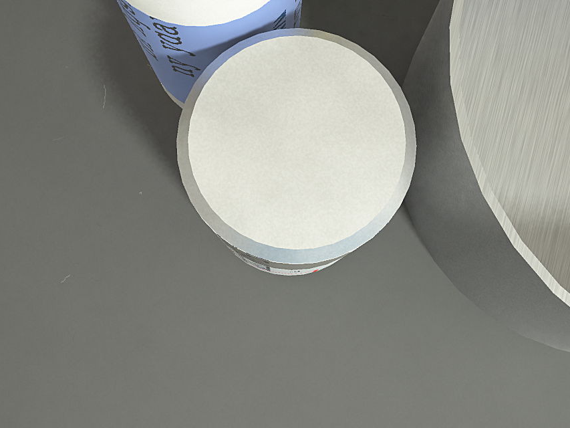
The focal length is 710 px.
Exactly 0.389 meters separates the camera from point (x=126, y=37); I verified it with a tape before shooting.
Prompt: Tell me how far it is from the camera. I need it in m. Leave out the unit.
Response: 0.389

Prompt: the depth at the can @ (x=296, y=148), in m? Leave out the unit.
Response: 0.252

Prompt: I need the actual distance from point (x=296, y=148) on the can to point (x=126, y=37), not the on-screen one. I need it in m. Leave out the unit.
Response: 0.18

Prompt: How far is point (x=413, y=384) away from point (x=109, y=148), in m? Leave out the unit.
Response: 0.203

